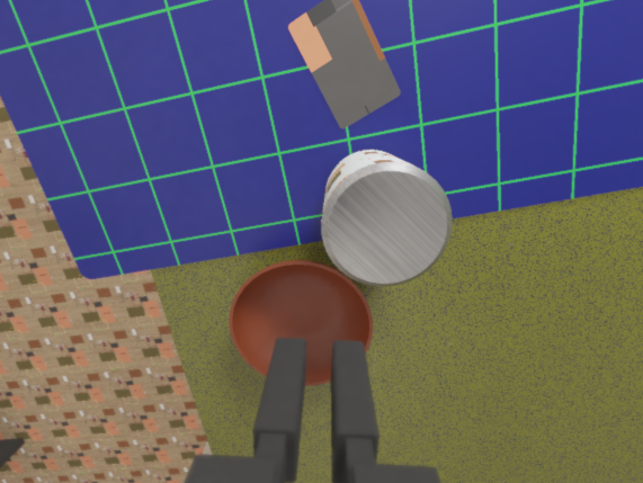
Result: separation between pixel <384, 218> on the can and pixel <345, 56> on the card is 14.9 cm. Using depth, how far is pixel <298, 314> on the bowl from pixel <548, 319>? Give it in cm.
24.2 cm
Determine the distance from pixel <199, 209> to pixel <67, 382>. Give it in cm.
179.4 cm
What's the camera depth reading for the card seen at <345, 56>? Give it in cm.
25.9 cm
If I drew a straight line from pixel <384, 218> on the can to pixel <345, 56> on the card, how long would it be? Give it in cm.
14.9 cm
